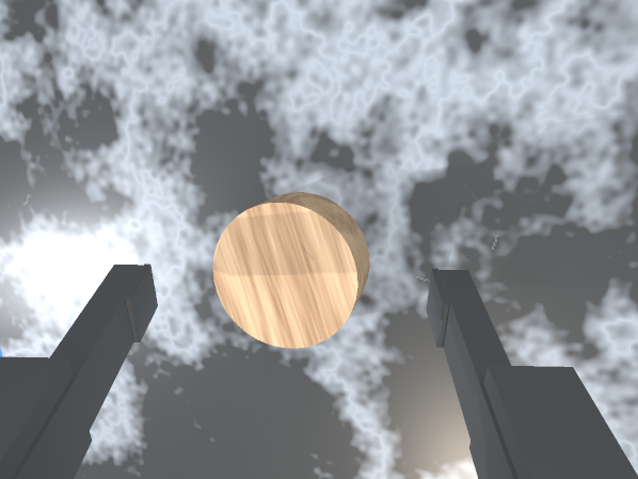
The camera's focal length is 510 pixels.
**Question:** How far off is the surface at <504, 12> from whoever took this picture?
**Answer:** about 16 centimetres

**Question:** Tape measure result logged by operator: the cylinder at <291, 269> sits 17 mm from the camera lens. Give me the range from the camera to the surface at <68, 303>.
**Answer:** about 23 centimetres

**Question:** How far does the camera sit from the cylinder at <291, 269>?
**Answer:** 17 mm can't be right. It looks like about 17 centimetres.

